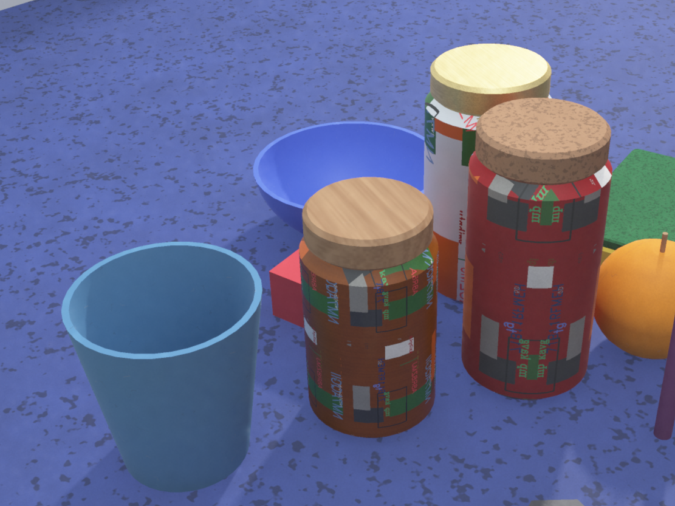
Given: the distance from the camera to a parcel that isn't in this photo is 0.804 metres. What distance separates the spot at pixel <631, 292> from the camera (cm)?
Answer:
48
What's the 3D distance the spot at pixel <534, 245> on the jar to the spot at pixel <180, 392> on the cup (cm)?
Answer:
16
